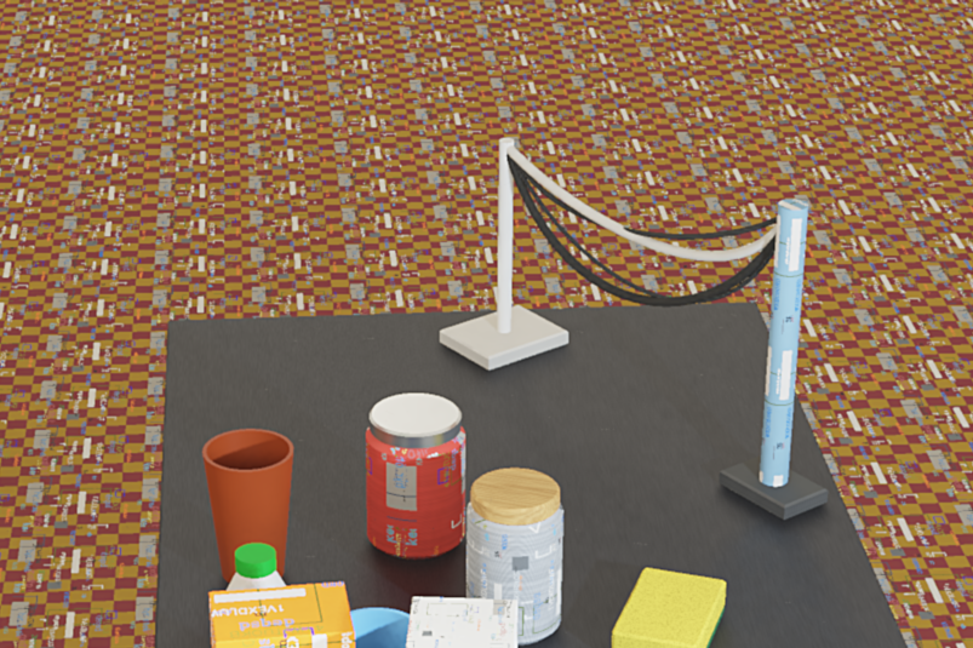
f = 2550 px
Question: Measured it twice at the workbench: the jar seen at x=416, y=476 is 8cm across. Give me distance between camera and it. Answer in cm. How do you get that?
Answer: True span ≈ 8.0 cm (from the question)
Edge pixels: (366, 476), (464, 476)
Apparent span = 464 - 366 = 98 px
Distance = focal length × true span / apparent span = 2550 × 8.0 / 98 = 208.2 cm
